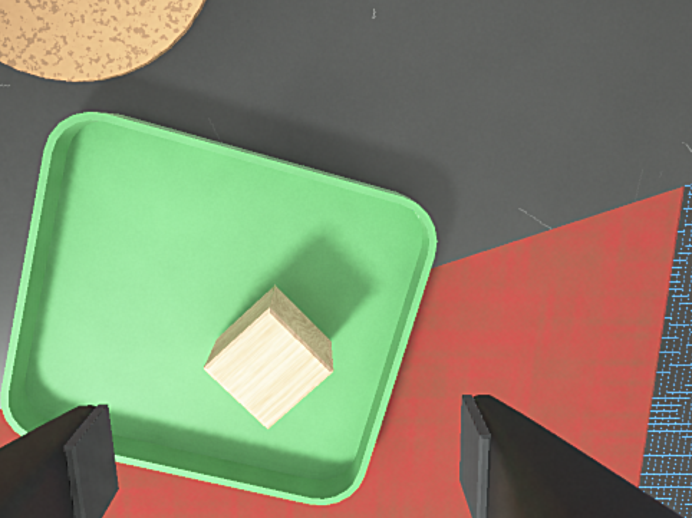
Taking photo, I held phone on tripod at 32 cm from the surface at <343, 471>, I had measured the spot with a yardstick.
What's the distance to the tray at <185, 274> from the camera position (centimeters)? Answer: 29.3 cm.
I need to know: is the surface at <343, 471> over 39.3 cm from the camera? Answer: No.
